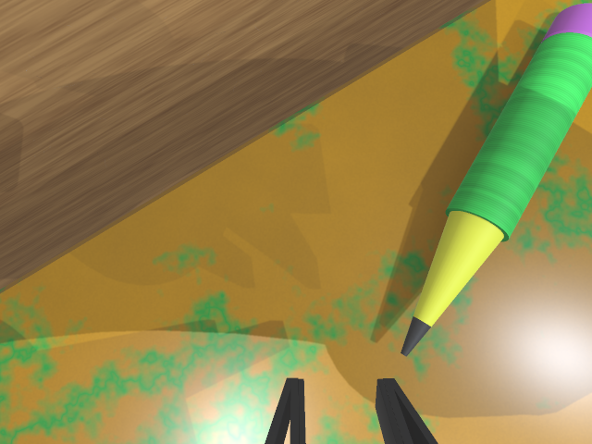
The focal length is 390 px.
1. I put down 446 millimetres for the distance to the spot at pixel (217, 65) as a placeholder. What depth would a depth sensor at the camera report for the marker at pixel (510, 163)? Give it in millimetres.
approximately 107 millimetres
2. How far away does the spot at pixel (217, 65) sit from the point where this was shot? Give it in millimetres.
approximately 367 millimetres
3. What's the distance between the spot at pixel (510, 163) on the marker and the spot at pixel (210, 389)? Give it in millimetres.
approximately 110 millimetres
